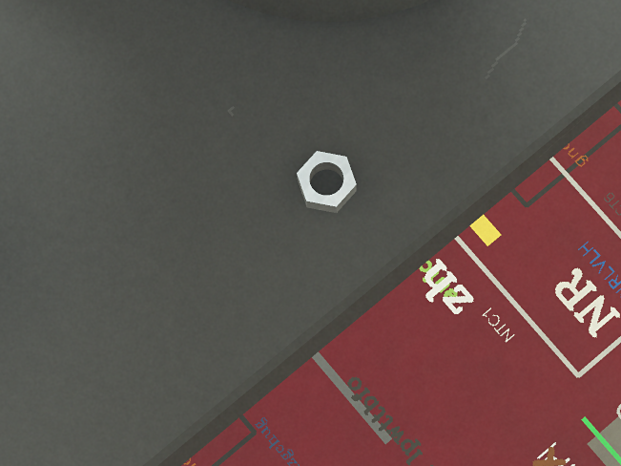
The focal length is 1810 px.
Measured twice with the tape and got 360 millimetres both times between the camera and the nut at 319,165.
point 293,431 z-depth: 1097 millimetres
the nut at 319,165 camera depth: 360 millimetres
